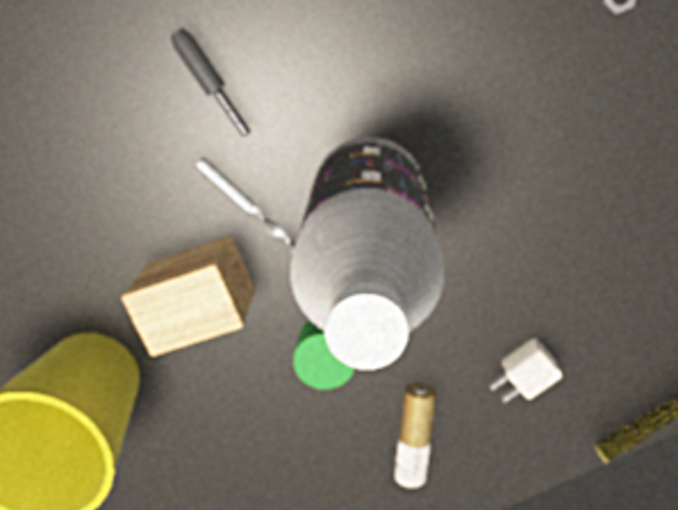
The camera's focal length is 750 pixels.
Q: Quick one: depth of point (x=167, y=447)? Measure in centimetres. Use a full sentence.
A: The camera sees point (x=167, y=447) at a depth of 53 cm.
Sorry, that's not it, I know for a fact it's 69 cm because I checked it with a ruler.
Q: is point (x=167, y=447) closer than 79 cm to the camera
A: Yep.
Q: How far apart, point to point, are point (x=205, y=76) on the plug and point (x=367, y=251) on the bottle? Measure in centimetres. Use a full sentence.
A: A straight line from point (x=205, y=76) on the plug to point (x=367, y=251) on the bottle would be 23 cm long.
